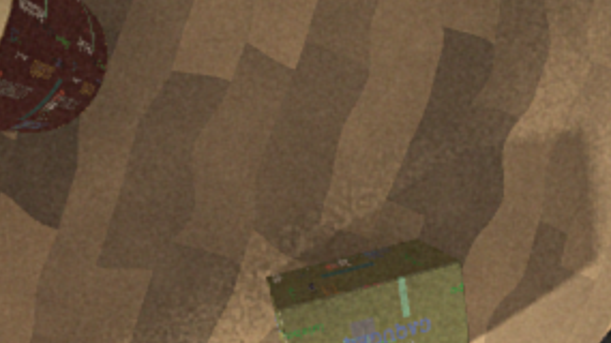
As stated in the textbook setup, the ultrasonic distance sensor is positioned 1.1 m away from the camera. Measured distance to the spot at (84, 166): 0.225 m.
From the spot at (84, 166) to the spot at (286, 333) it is 0.116 m.
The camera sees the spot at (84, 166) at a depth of 0.225 m.
